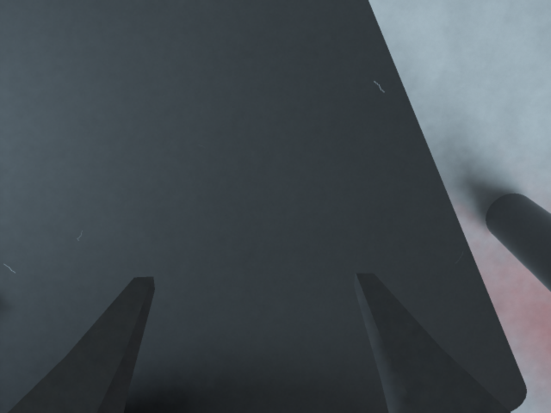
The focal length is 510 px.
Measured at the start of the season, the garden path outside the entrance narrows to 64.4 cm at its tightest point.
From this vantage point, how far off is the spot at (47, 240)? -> ~26.6 cm
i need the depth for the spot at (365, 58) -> ~23.4 cm
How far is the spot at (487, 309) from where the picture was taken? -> ~27.7 cm
